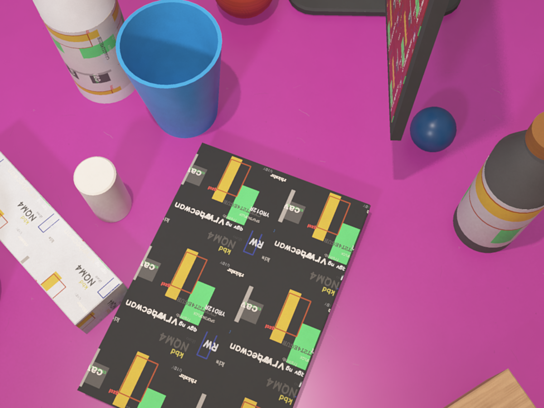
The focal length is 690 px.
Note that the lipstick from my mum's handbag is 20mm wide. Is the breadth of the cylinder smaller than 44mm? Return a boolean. true
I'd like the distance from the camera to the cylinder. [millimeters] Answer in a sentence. The camera is 540mm from the cylinder.
